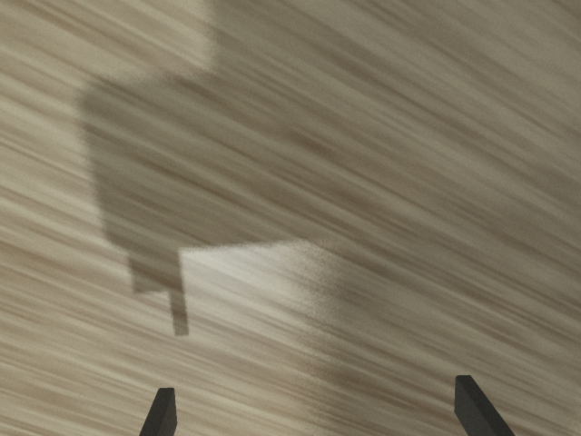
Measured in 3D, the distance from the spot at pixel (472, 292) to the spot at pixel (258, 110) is 106 millimeters.
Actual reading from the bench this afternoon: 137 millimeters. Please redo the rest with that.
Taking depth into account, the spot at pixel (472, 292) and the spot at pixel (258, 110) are 137 millimeters apart.
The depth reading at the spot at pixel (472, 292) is 250 millimeters.
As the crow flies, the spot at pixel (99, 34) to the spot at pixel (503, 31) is 158 millimeters.
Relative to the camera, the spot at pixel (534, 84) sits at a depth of 214 millimeters.
